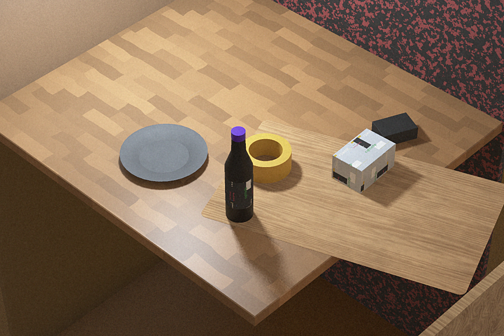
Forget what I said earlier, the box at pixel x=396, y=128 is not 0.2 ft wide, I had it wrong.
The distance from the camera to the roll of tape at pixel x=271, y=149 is 9.5 ft.
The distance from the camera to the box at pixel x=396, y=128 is 9.5 ft.
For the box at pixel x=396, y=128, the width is 0.3 ft.
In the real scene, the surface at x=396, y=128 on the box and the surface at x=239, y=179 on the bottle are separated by 1.5 ft, point to point.
